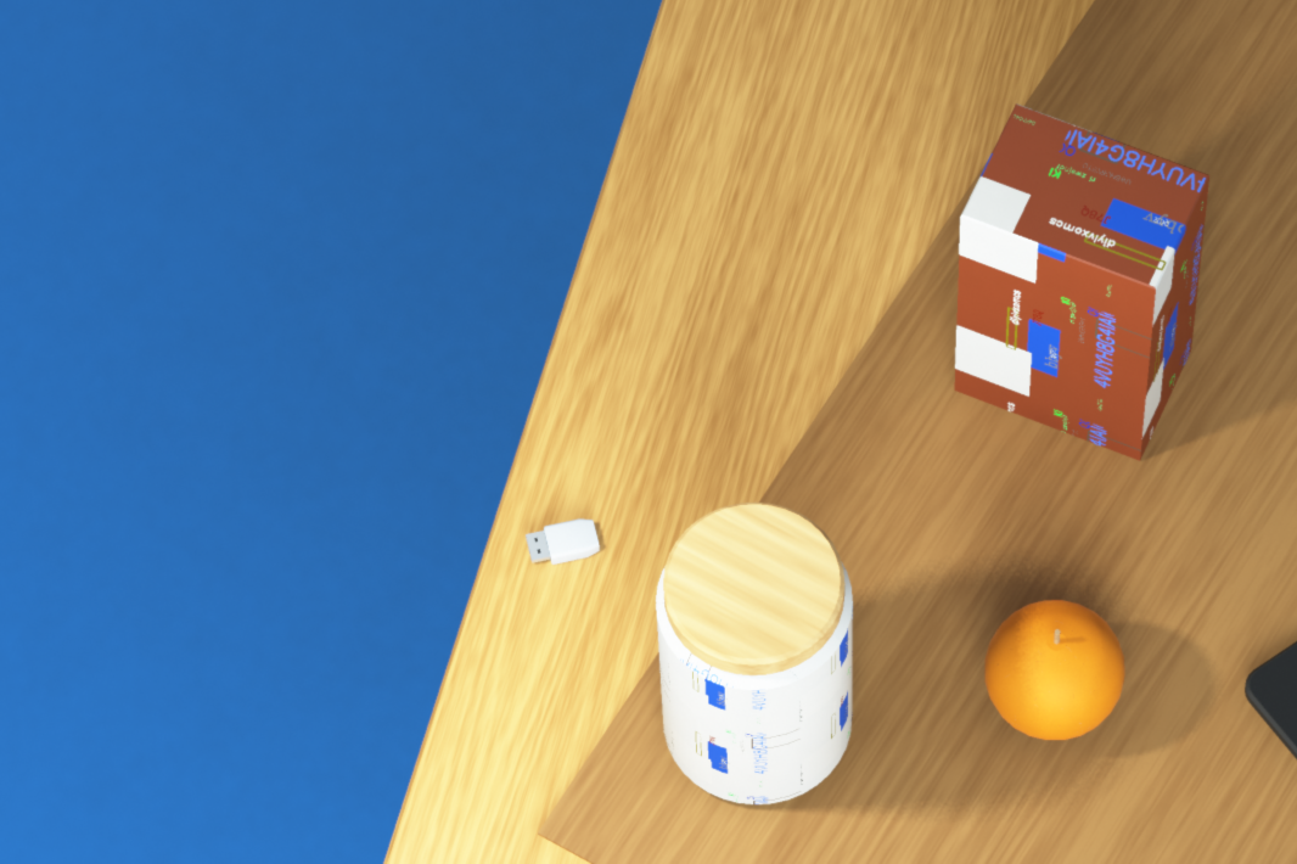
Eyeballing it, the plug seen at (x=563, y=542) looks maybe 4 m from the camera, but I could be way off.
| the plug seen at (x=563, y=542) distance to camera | 2.9 m |
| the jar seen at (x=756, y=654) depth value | 2.7 m |
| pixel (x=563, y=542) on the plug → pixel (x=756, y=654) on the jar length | 0.2 m |
